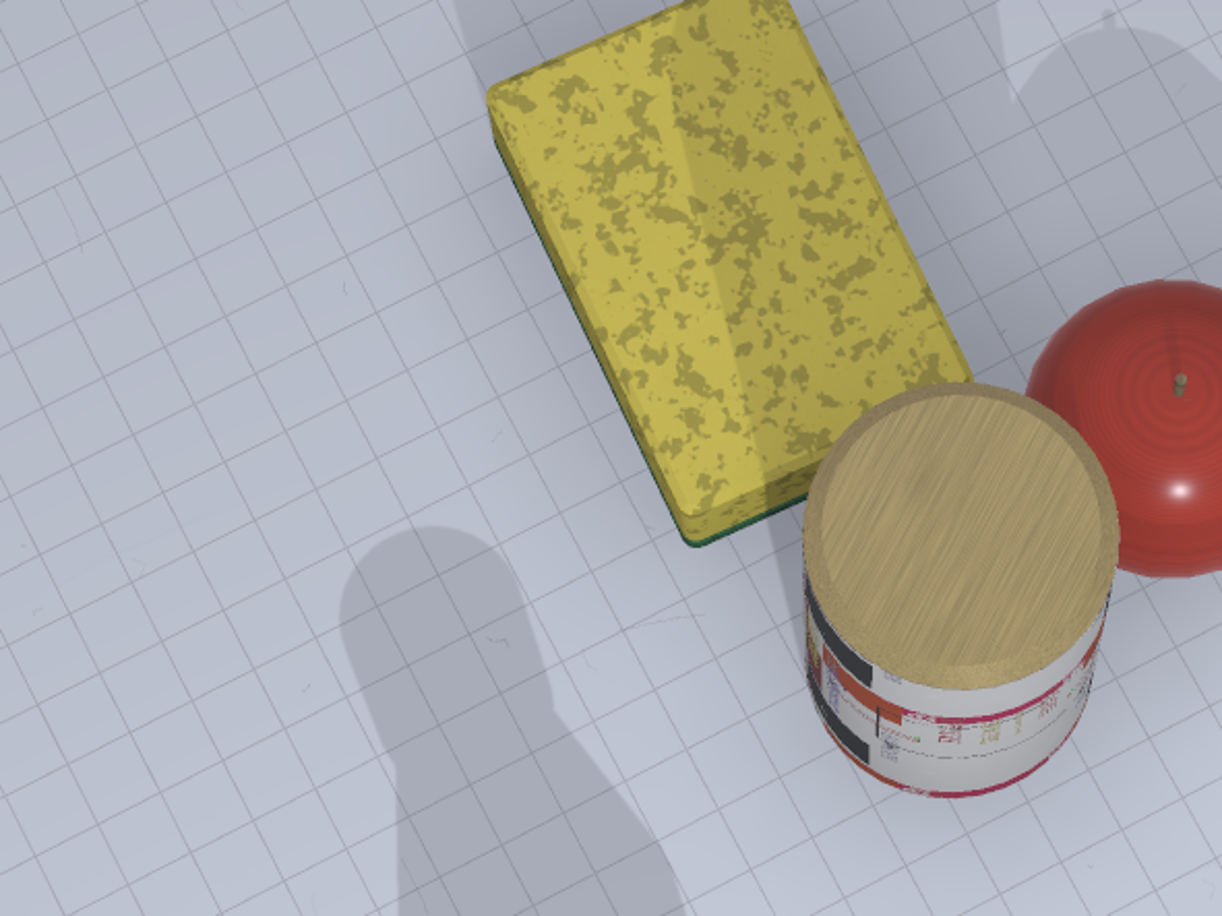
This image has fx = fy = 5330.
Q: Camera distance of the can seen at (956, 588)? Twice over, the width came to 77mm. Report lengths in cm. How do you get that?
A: Physical size = 7.7 cm (as stated)
Opposite edges: (803, 590), (1111, 590)
Apparent size = 1111 - 803 = 308 px
Distance = focal length * physical size / apparent size = 5330 * 7.7 / 308 = 133.2 cm
